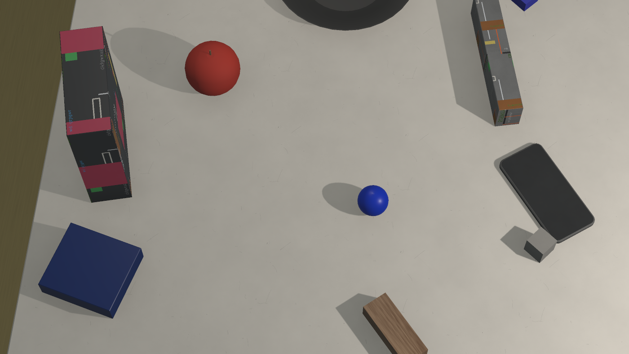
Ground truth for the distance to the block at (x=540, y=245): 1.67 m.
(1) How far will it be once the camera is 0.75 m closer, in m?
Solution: 0.92 m
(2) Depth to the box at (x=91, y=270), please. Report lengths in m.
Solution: 1.66 m
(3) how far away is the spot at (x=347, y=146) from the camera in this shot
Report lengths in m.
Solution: 1.77 m
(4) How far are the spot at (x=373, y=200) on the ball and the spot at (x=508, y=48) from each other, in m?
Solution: 0.31 m
